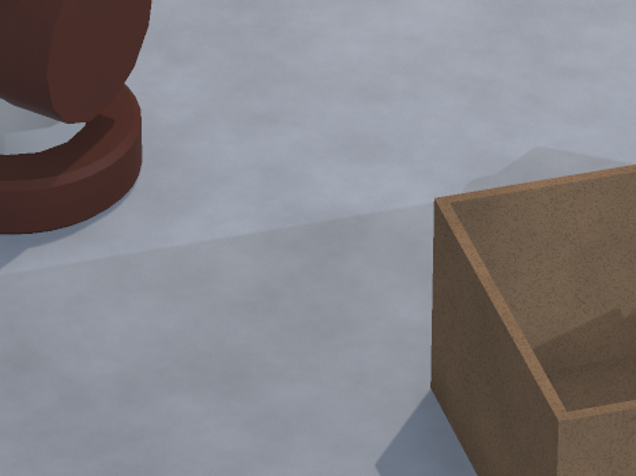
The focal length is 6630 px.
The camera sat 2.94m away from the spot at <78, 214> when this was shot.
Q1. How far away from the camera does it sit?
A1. 2.94m.

